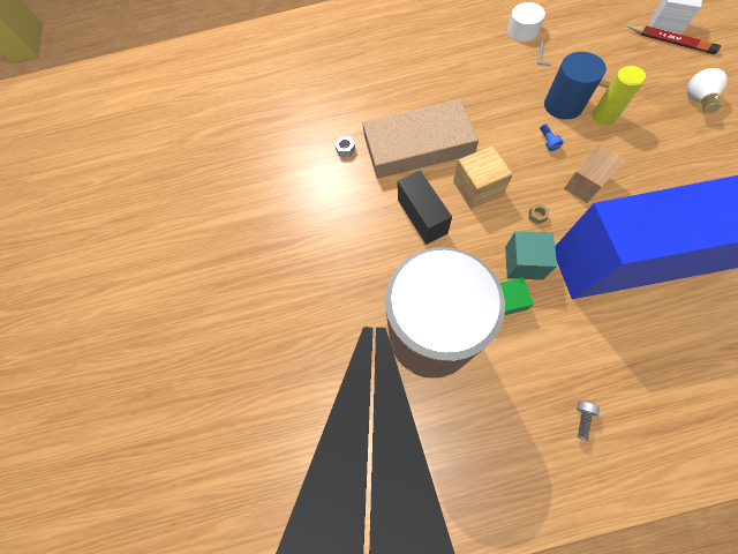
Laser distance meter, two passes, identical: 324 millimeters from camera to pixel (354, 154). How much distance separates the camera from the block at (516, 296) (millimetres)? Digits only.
252

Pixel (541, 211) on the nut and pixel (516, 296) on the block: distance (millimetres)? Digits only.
80

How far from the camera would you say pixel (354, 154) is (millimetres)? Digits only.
324

